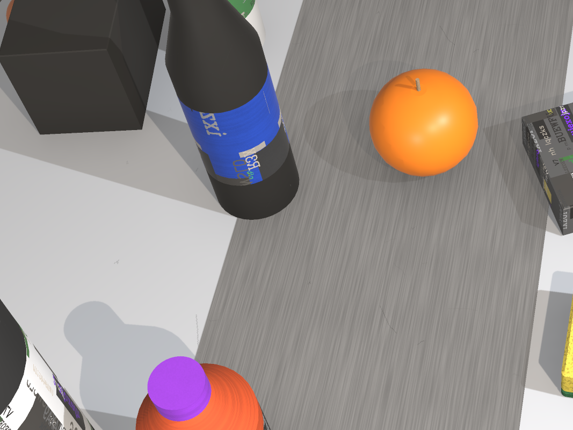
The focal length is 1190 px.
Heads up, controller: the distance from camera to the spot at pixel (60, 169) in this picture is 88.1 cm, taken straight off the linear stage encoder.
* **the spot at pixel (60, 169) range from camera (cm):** 88.1
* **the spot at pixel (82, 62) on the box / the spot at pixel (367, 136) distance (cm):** 20.7
